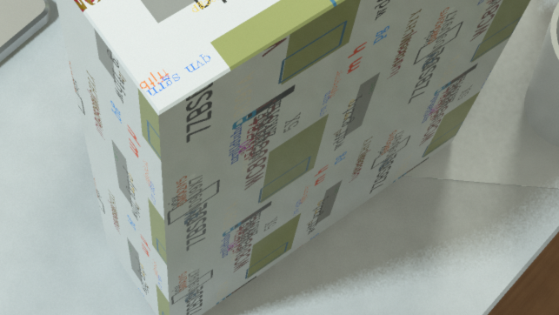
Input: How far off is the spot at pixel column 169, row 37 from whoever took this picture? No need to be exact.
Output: 13 inches
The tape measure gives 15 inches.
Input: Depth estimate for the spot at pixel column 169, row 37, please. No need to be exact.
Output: 15 inches
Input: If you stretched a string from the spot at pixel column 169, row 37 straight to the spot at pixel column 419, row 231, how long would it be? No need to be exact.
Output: 14 inches
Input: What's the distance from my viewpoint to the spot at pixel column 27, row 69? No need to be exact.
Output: 28 inches
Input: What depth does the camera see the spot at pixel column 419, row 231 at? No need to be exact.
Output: 28 inches
